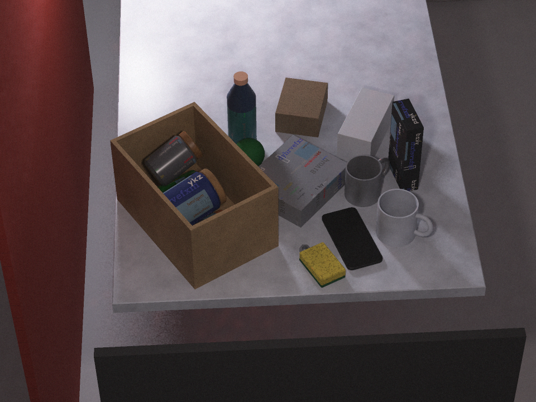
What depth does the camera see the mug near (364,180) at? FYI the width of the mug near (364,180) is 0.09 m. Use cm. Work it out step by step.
Real size ≈ 9.0 cm (from the question)
Edges: (345, 178), (381, 183)
Size in the image = √((381 - 345)² + (183 - 178)²) = 36 px
Focal length ≈ 1440 px
Depth = focal length · real size / size in the image = 1440 · 9.0 / 36 = 360.0 cm
